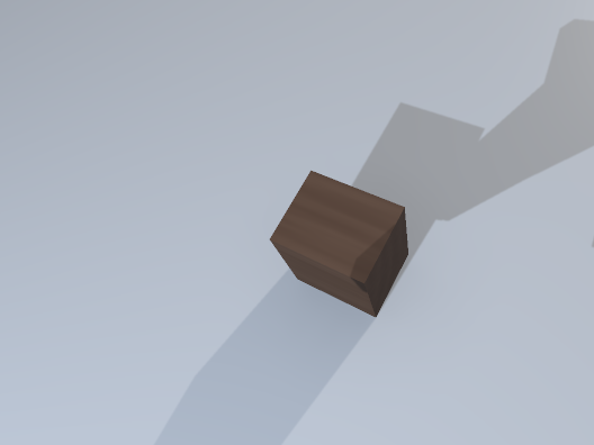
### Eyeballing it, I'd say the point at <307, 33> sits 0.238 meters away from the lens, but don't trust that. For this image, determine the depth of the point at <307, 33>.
0.268 meters.

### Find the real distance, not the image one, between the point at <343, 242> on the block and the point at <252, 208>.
0.074 meters.

